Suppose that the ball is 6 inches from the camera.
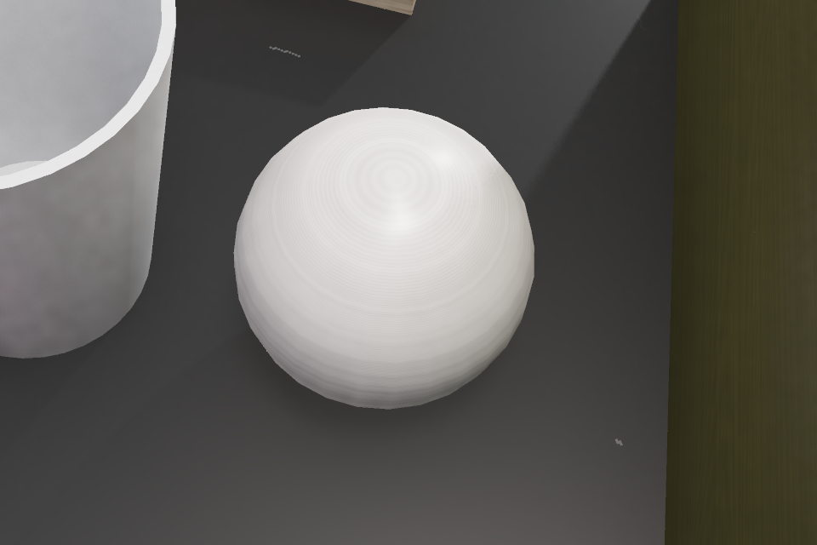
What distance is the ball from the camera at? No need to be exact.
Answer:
6 inches.
